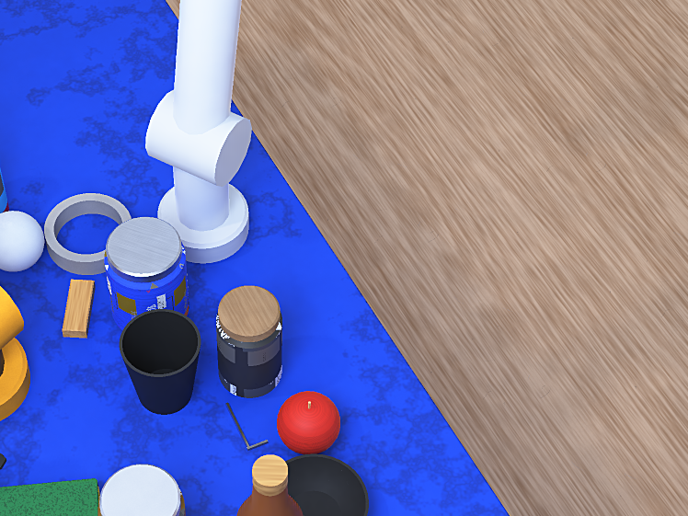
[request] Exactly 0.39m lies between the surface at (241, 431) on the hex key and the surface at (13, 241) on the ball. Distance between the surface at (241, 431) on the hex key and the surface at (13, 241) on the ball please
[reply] 0.39m
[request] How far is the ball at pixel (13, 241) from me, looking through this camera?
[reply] 1.89m
